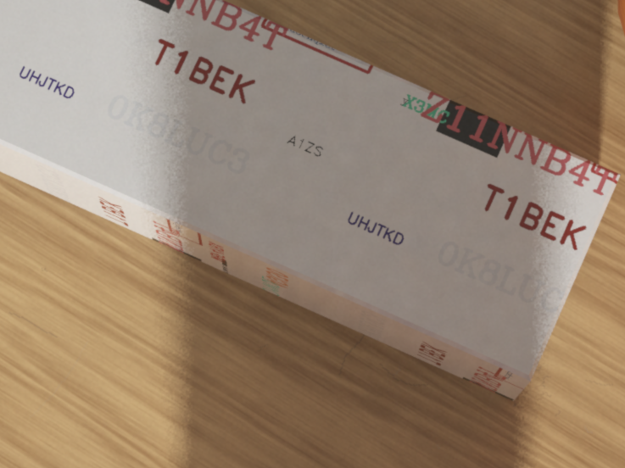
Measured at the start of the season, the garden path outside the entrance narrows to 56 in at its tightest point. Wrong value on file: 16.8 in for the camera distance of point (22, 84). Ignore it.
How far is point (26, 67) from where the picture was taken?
17.5 in
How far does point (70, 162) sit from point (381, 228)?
2.4 in
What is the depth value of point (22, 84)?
17.5 in
